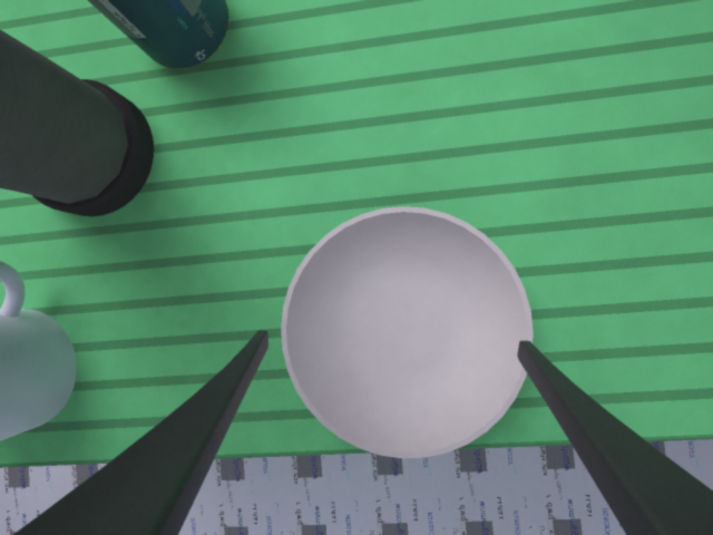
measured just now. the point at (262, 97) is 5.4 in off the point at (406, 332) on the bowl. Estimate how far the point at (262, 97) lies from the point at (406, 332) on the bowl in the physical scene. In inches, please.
5.4
